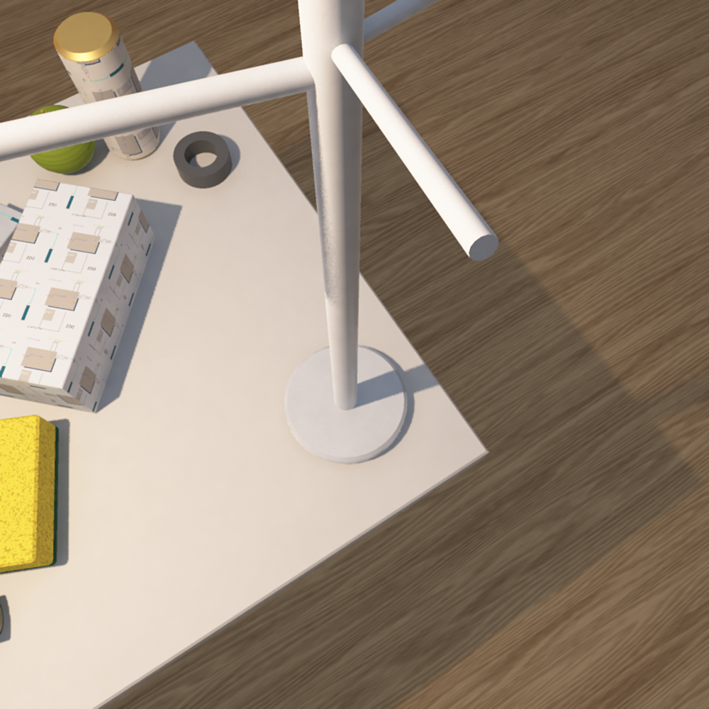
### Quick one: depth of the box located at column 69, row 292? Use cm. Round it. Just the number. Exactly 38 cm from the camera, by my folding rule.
38

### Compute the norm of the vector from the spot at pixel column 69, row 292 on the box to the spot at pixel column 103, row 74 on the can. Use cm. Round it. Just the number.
14

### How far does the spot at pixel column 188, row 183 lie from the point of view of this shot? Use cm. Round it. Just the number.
46

